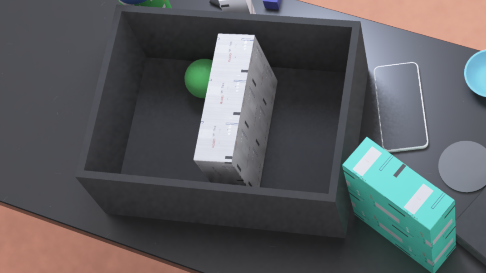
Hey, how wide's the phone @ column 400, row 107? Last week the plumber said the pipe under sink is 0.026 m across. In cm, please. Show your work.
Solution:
Depth ≈ 192.9 cm
Edge pixels: (378, 110), (423, 104)
Size in the image = sqrt((423 - 378)^2 + (110 - 104)^2) = 45 px
Focal length ≈ 1170 px
Actual size = depth * size in the image / focal length = 192.9 * 45 / 1170 = 7.4 cm
